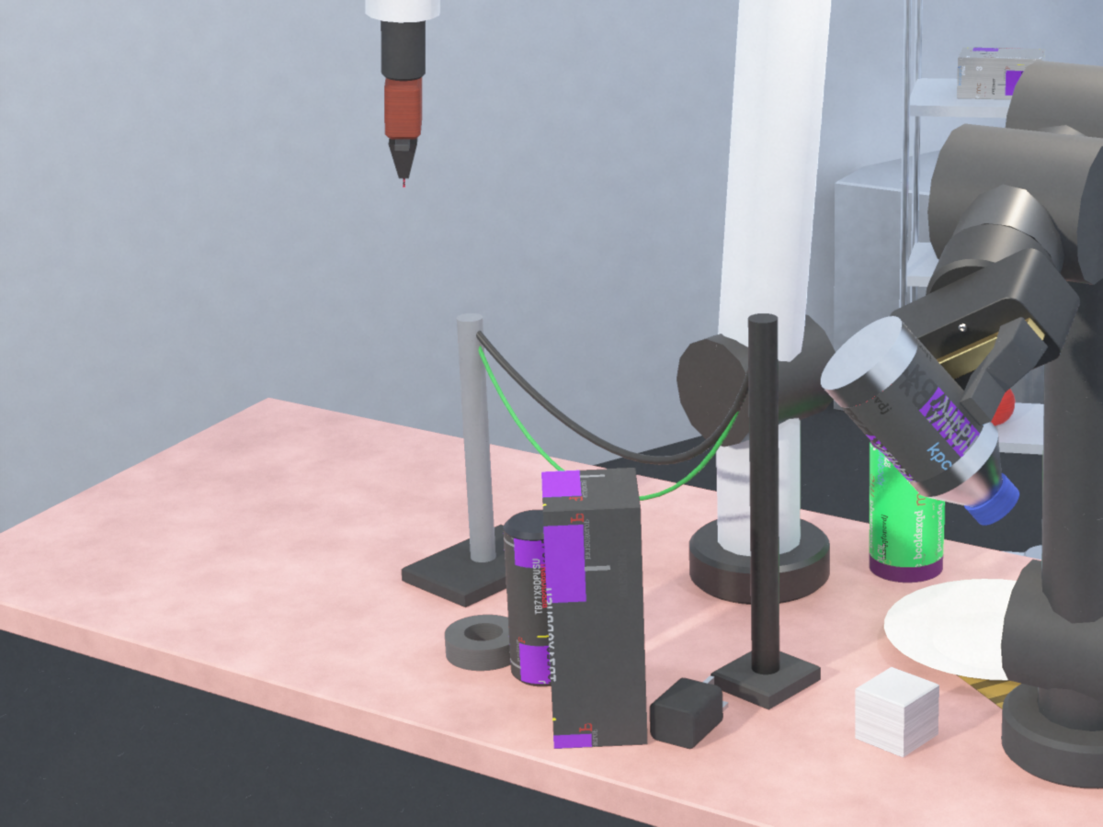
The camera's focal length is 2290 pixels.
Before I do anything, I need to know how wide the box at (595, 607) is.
~7 cm
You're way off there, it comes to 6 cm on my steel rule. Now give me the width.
6 cm
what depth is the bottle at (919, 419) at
~112 cm
